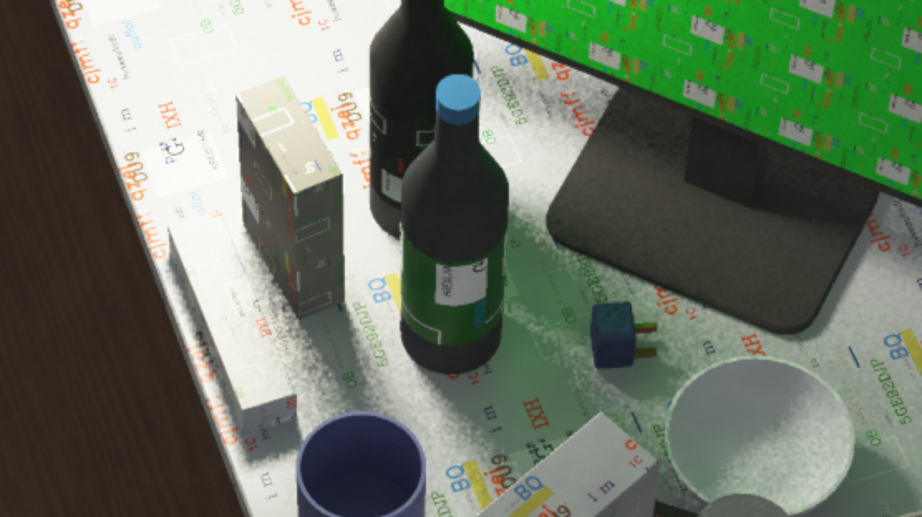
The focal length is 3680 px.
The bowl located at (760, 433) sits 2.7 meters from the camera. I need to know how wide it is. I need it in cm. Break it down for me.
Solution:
Distance from the camera ≈ 270.0 cm (as stated)
Opposite edges: (665, 420), (852, 449)
Span in pixels = √((852 - 665)² + (449 - 420)²) = 189 px
True span = distance from the camera · span in pixels / focal length = 270.0 · 189 / 3680 = 13.9 cm
